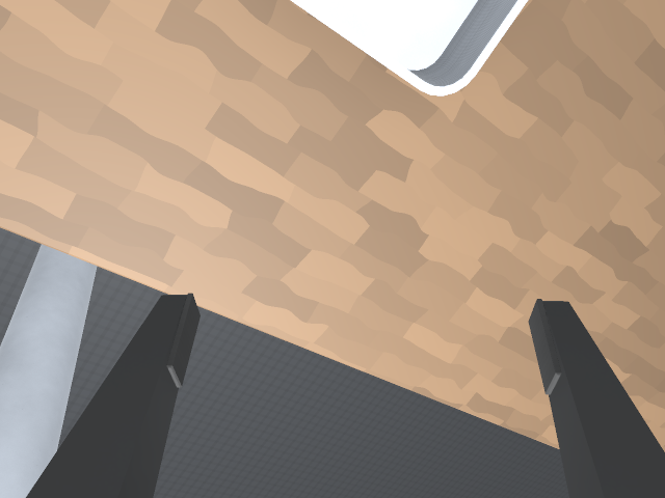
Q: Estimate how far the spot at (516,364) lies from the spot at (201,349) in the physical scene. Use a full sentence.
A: A straight line from the spot at (201,349) to the spot at (516,364) would be 997 millimeters long.
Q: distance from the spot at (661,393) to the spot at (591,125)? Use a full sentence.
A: The Euclidean distance from the spot at (661,393) to the spot at (591,125) measures 327 millimeters.
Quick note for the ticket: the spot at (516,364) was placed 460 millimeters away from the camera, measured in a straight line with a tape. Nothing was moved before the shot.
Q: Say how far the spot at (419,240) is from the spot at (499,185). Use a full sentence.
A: The direct distance between the spot at (419,240) and the spot at (499,185) works out to 64 millimeters.
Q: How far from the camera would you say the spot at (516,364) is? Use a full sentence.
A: The camera is separated from the spot at (516,364) by 460 millimeters.
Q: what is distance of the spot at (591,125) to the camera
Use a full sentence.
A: The spot at (591,125) sits 359 millimeters from the camera.
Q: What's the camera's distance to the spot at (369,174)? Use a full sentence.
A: The range from the camera to the spot at (369,174) is 338 millimeters.
